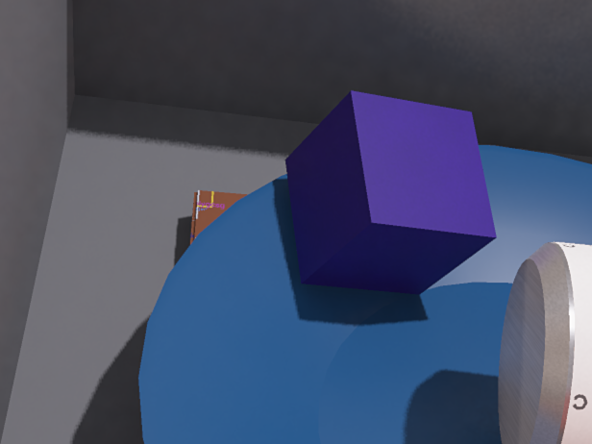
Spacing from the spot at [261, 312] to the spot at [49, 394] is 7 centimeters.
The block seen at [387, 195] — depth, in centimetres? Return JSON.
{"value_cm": 34.7}
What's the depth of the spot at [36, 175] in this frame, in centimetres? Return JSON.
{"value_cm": 38}
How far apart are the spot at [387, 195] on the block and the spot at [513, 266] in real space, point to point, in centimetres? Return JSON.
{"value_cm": 7.5}
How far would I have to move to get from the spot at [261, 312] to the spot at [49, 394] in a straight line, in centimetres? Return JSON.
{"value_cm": 7}
